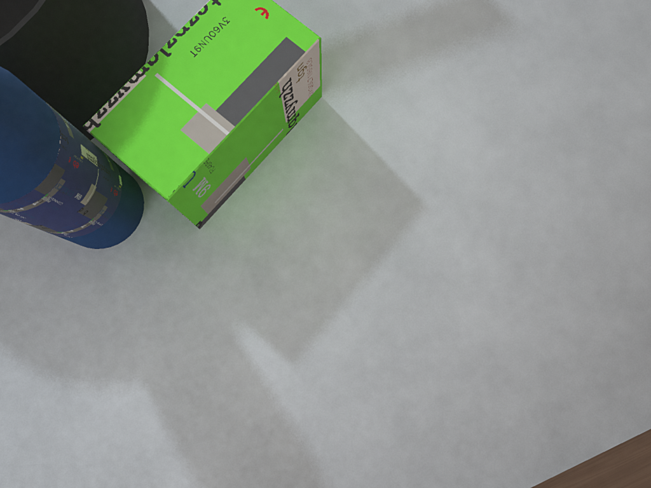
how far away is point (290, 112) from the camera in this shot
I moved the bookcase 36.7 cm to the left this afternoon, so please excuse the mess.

34.1 cm

